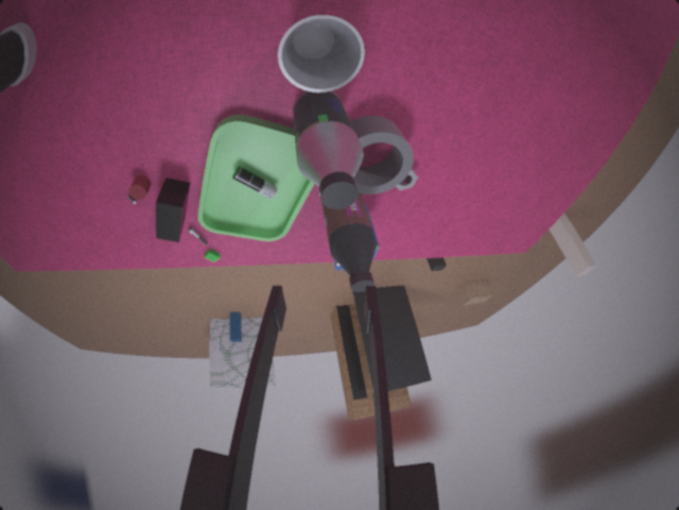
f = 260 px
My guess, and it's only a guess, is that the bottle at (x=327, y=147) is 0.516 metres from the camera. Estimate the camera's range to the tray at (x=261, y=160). 0.349 metres
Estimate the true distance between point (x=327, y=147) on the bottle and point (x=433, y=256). 0.543 metres
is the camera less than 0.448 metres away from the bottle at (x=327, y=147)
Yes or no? yes
